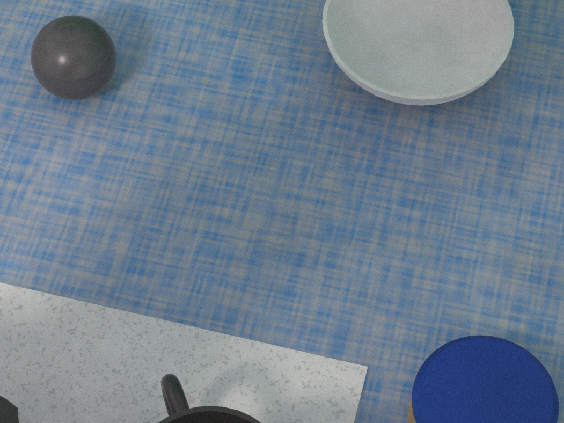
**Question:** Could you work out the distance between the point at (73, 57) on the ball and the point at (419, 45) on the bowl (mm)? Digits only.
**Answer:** 240

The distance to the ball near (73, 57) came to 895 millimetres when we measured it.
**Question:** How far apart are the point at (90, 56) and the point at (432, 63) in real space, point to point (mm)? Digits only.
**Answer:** 235

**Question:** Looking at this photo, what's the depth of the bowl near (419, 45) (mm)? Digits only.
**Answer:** 958

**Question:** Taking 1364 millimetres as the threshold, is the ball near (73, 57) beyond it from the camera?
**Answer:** no

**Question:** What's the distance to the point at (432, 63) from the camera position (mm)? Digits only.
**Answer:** 949

